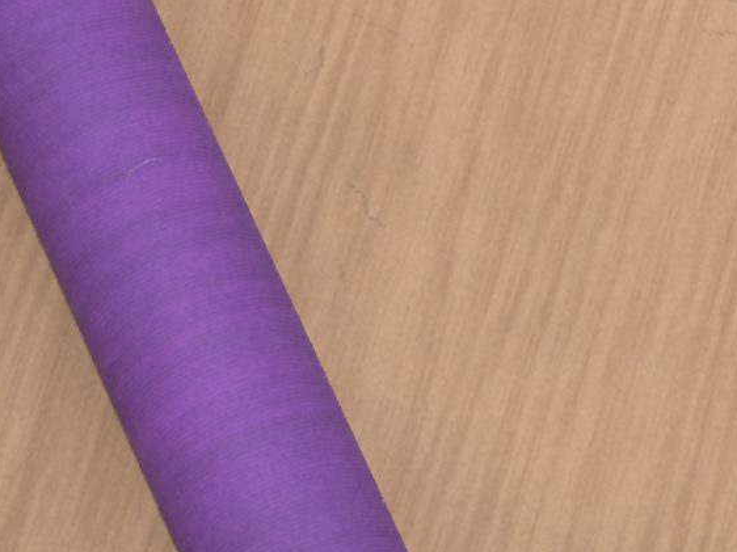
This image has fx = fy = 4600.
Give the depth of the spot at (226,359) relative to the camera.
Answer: about 540 mm
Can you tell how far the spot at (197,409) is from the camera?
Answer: about 539 mm
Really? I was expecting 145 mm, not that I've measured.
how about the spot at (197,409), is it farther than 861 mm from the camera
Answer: no
